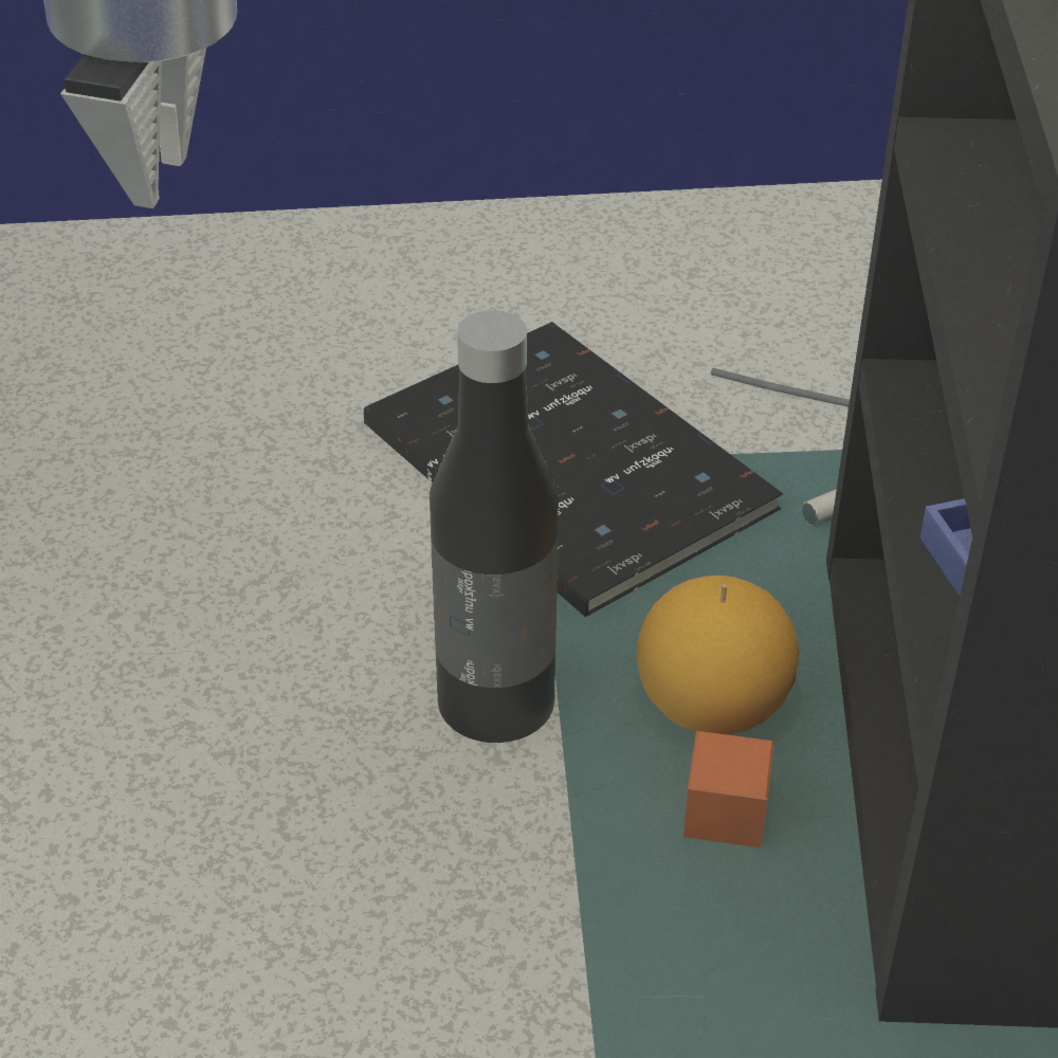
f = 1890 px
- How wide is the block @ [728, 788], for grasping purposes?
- 0.04 m
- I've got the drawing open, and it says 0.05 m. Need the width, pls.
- 0.05 m
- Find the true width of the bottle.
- 0.08 m
